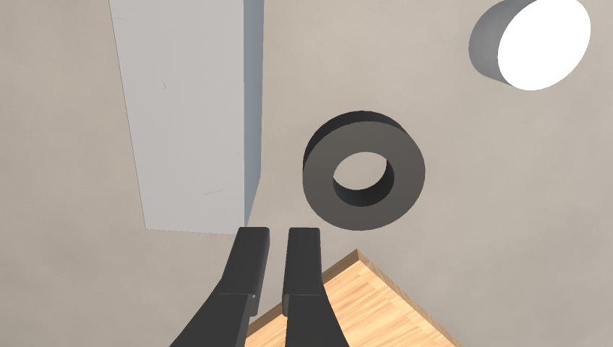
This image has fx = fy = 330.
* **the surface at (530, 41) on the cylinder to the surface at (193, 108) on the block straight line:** 0.136 m
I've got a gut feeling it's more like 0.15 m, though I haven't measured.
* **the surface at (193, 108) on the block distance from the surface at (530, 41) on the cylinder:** 0.136 m
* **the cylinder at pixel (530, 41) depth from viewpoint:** 0.136 m
